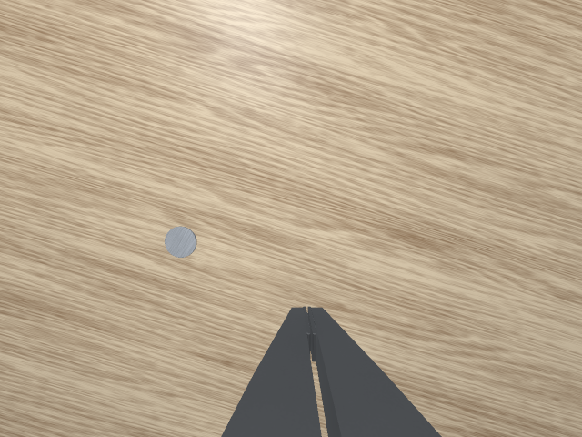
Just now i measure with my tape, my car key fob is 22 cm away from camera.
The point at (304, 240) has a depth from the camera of 16 cm.
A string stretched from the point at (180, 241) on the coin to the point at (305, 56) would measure 16 cm.
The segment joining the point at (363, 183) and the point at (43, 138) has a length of 23 cm.
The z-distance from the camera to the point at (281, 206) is 16 cm.
